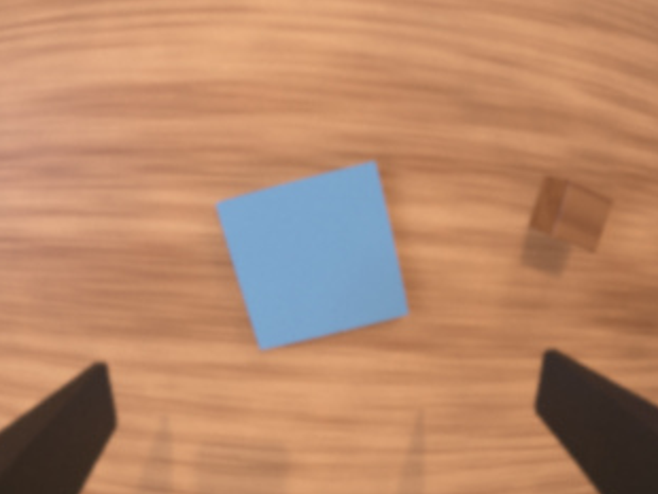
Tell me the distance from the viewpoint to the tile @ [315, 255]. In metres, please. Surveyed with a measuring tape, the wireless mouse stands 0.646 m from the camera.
0.169
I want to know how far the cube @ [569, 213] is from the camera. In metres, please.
0.155
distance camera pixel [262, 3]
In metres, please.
0.156
